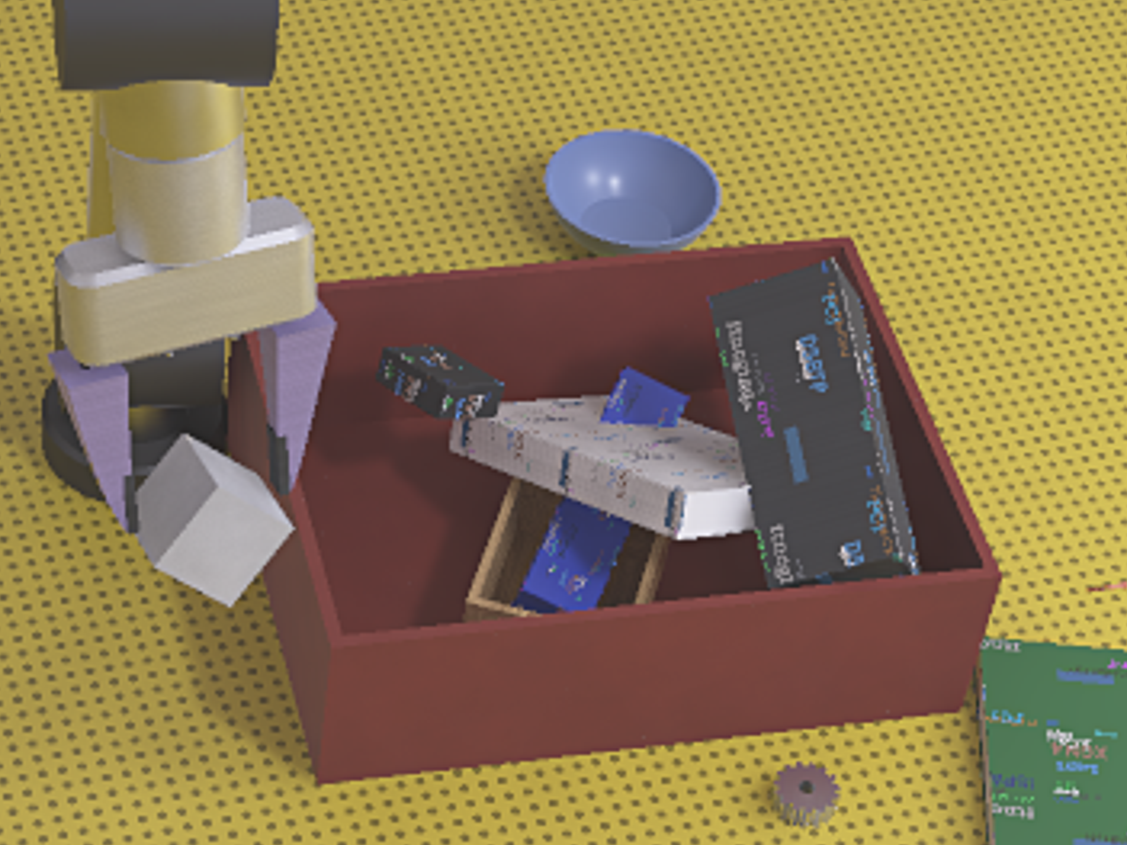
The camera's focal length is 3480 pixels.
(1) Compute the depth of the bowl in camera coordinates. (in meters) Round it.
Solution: ~2.4 metres.
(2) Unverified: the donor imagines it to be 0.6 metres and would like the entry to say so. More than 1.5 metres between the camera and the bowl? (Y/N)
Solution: Y.
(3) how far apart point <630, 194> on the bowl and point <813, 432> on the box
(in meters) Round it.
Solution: ~0.4 metres.
